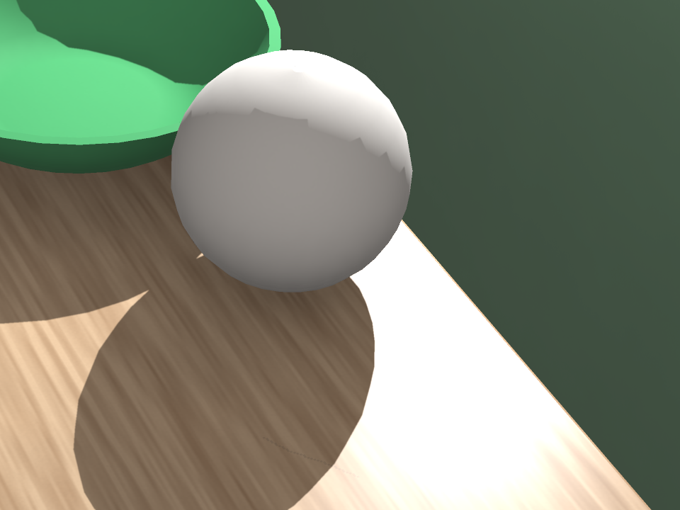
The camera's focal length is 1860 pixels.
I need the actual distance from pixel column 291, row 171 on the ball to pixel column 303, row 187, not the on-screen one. About 0.004 meters
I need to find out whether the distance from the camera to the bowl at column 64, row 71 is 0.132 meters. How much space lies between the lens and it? About 0.51 meters
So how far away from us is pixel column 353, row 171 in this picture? About 0.414 meters
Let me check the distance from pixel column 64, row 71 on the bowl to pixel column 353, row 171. About 0.128 meters
